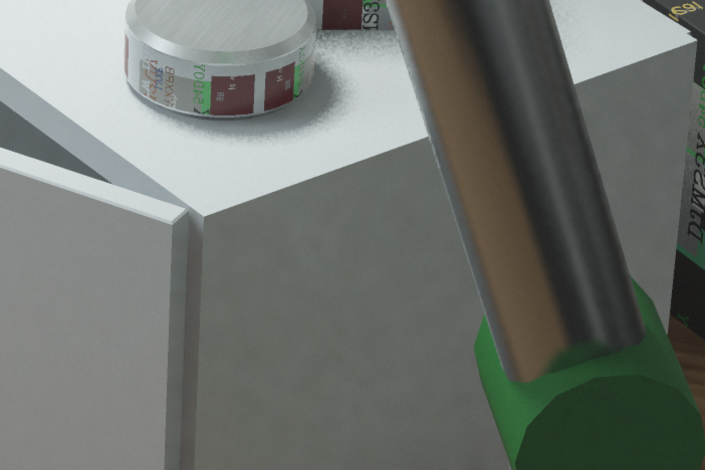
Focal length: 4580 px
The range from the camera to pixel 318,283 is 2.02 meters.
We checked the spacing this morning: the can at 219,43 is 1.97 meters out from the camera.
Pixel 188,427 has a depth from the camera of 1.97 meters.
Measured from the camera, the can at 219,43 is 1.97 meters away.
